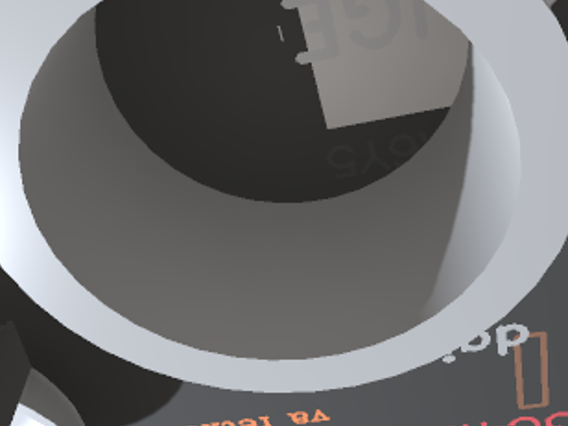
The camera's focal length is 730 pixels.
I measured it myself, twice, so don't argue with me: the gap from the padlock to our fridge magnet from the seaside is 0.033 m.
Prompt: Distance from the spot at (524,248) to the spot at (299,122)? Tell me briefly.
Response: roughly 0.061 m

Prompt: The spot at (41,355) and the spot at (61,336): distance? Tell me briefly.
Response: About 0.011 m, straight-line.

